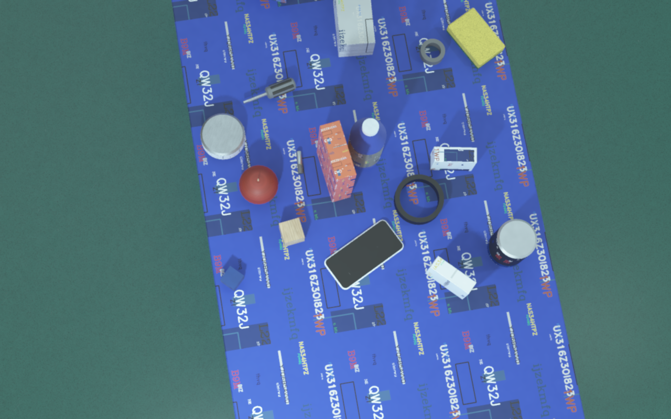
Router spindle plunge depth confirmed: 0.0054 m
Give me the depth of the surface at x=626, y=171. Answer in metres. Around 3.2 m
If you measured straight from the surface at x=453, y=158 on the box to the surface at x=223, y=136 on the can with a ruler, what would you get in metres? Around 0.4 m
